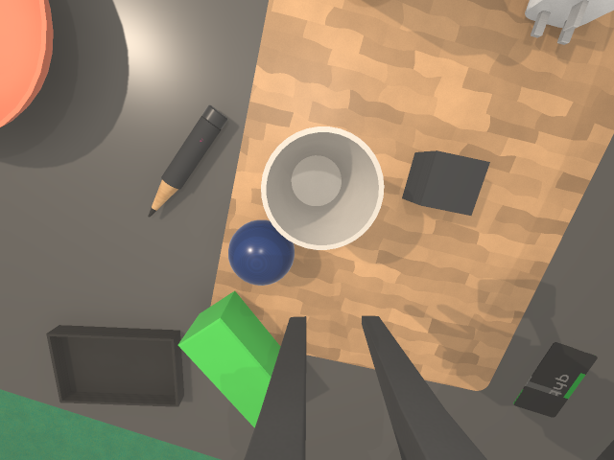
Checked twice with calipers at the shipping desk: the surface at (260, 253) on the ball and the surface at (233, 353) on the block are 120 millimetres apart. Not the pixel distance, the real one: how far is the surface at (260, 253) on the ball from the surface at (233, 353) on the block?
120 millimetres
